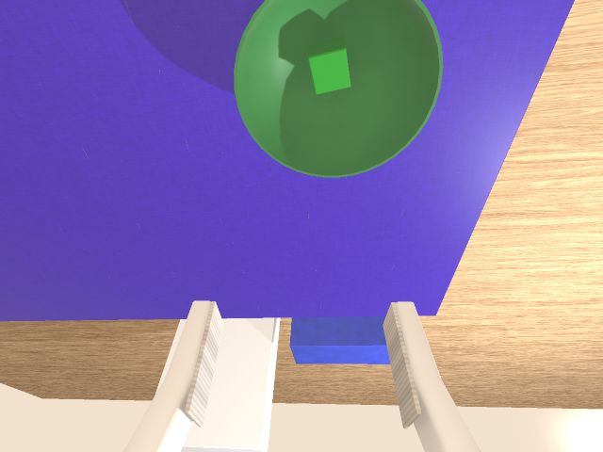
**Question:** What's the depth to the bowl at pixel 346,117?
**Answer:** The bowl at pixel 346,117 sits about 377 mm away.

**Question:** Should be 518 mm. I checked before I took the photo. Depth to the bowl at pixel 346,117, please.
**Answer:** That's given as 518 mm.

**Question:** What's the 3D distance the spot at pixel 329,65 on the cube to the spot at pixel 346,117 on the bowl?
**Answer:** 112 mm

